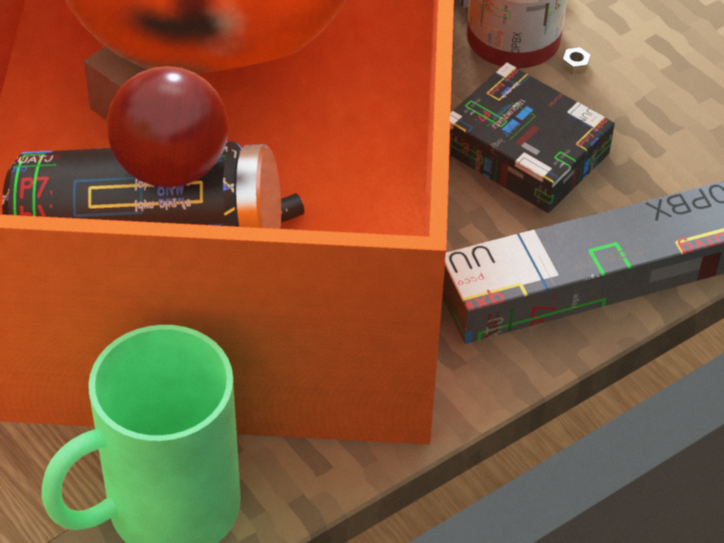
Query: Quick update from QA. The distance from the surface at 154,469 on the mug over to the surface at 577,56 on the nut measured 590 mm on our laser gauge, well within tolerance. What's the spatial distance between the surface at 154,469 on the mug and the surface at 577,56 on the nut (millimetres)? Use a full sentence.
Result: The distance from the surface at 154,469 on the mug to the surface at 577,56 on the nut is 590 mm.
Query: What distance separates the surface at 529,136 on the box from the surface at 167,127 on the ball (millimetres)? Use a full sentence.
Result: Measured point to point, the surface at 529,136 on the box and the surface at 167,127 on the ball are 341 mm apart.
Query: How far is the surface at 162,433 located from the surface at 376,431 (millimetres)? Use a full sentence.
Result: The straight-line distance between the surface at 162,433 and the surface at 376,431 is 149 mm.
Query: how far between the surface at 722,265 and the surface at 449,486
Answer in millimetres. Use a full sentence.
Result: The vector from the surface at 722,265 to the surface at 449,486 has a length of 1160 mm.
